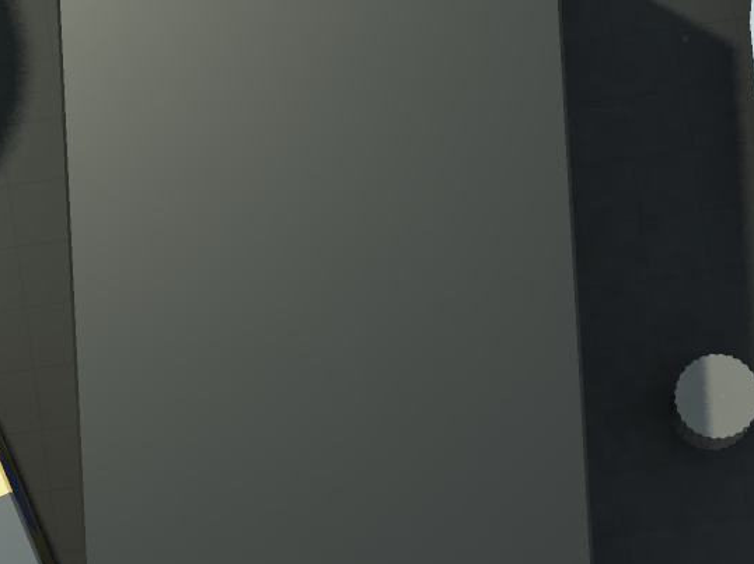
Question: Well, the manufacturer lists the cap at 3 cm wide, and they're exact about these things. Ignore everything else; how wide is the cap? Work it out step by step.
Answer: Physical span = 3.0 cm, as given
There's nothing to calculate: the width is 3.0 cm.
